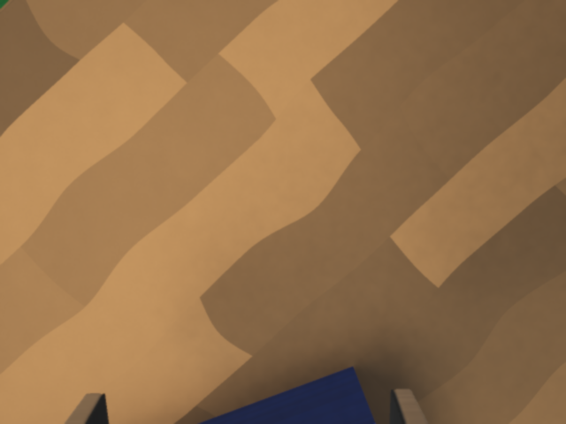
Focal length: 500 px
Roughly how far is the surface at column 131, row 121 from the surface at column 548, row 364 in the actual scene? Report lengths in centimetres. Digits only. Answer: 15.4
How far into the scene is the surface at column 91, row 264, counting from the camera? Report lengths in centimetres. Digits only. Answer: 15.4
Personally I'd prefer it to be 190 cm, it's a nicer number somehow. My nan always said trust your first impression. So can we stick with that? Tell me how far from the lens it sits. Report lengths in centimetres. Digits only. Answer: 15.4
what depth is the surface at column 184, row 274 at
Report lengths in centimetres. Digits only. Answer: 15.5
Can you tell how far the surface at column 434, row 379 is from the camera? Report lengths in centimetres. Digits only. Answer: 16.2
